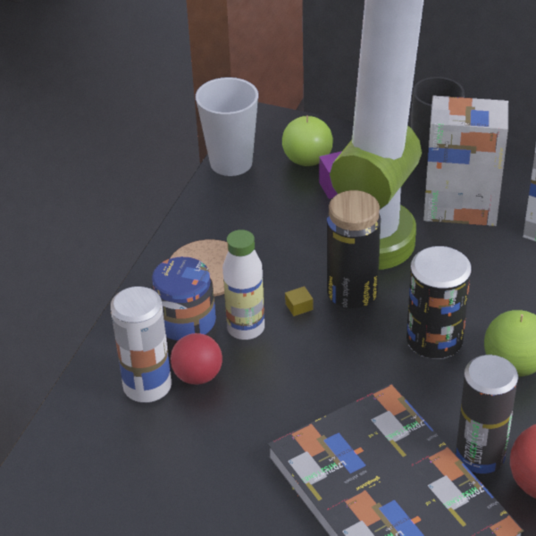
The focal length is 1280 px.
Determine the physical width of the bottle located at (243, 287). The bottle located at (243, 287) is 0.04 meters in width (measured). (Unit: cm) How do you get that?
Real span ~ 4.0 cm, as given
So the width is 4.0 cm.
